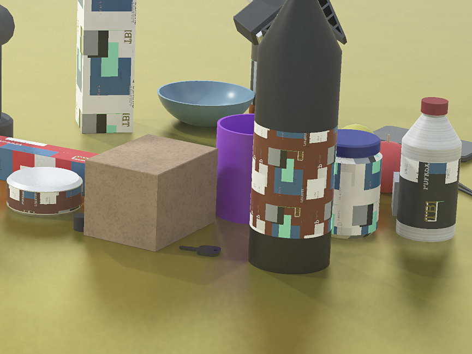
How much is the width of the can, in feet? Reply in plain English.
The can: about 0.3 feet.

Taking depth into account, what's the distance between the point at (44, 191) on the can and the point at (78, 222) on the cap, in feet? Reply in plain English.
Close to 0.2 feet.

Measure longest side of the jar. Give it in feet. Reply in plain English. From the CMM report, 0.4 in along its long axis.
I think there's been a mix-up: it looks like 0.4 feet, not 0.4 in.

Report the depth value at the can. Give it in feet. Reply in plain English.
Roughly 7.2 feet from the viewpoint.

